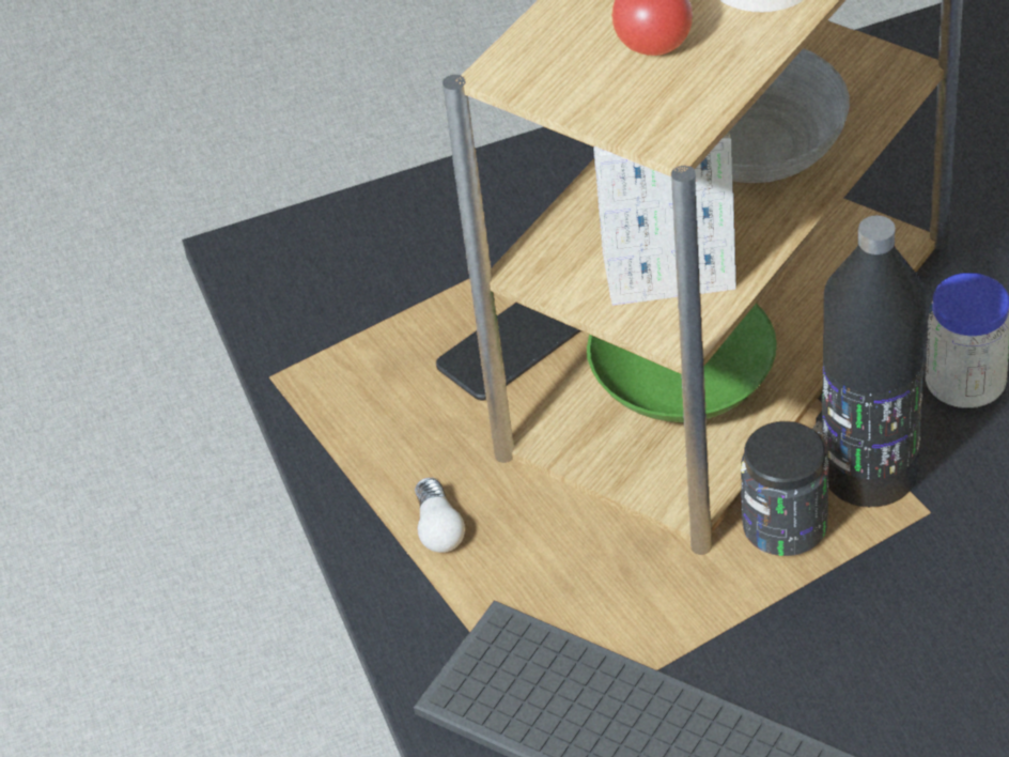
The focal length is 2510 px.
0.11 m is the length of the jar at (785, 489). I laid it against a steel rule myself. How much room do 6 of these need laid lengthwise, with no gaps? 0.66 m
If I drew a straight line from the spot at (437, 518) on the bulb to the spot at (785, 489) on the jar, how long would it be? about 0.29 m
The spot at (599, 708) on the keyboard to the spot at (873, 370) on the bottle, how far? about 0.34 m
